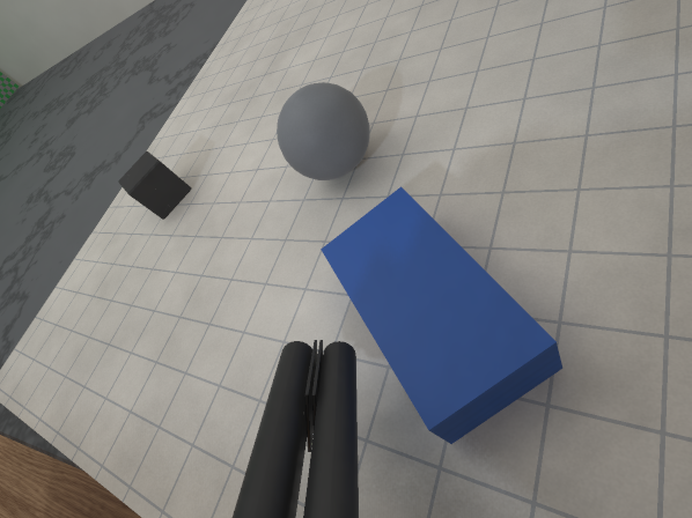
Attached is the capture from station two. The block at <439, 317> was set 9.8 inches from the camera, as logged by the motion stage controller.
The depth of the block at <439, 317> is 9.8 inches.
